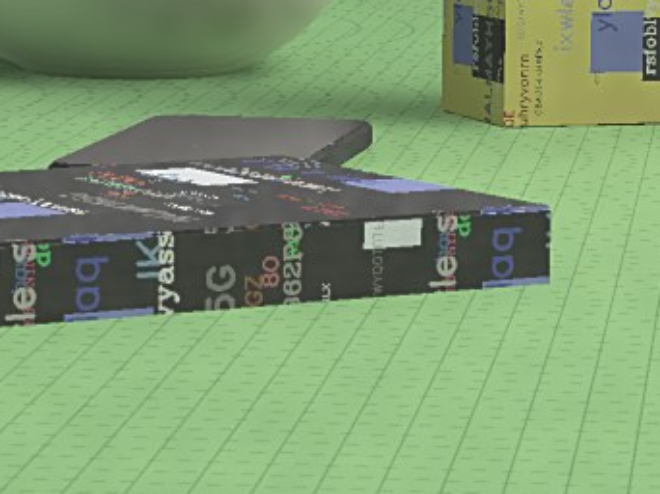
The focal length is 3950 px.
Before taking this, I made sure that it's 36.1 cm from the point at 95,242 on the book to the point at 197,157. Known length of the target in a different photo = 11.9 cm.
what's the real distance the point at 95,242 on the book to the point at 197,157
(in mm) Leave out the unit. 361
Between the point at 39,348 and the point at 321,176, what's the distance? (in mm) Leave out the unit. 242
